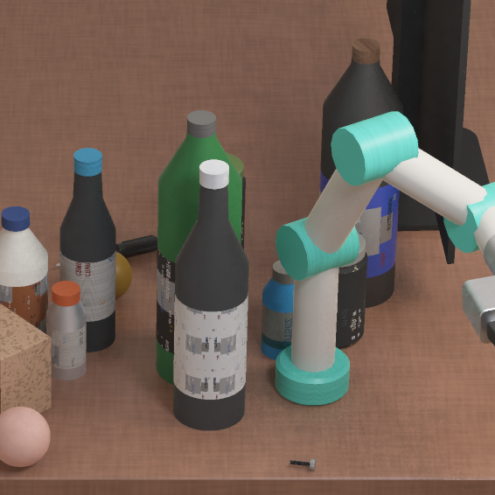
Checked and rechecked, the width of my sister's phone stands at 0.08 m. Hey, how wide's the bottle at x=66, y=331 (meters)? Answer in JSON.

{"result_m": 0.04}

